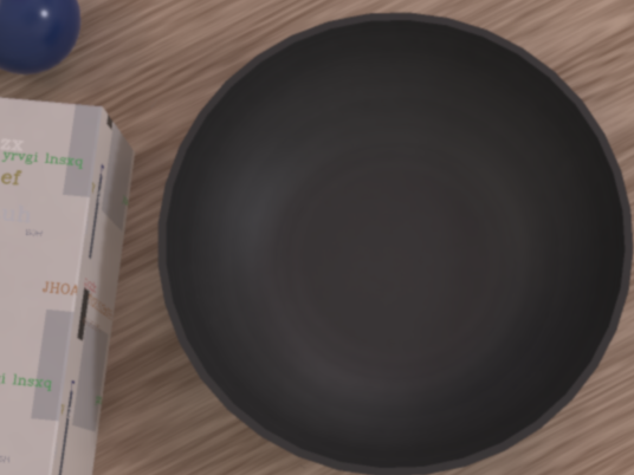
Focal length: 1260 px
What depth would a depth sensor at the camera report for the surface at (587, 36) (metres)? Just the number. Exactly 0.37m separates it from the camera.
0.37

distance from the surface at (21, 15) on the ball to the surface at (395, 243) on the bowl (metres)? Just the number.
0.119

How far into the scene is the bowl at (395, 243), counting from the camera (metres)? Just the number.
0.357

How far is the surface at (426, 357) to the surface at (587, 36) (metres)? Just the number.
0.107

